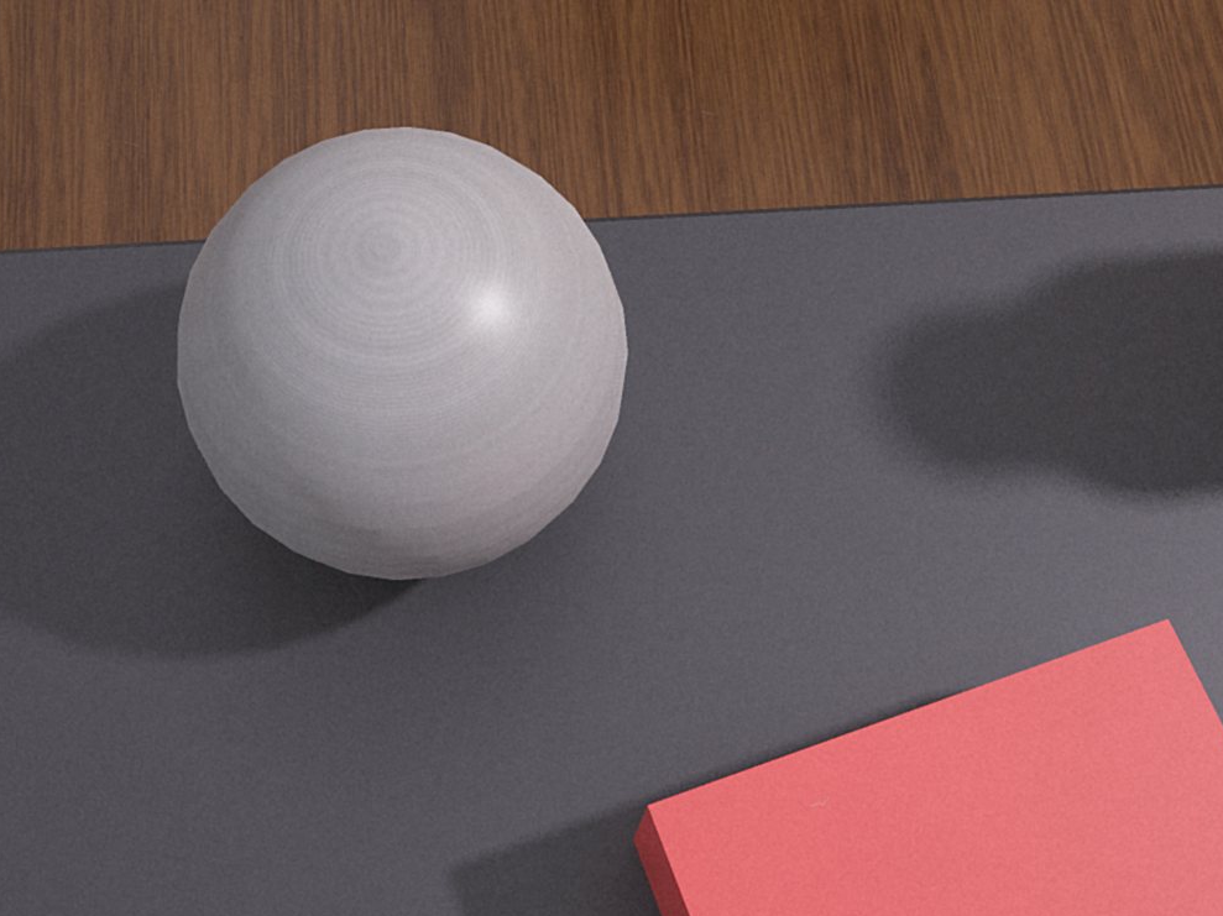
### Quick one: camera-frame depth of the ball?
Approximately 21.6 cm.

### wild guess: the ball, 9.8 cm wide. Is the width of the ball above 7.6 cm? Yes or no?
No

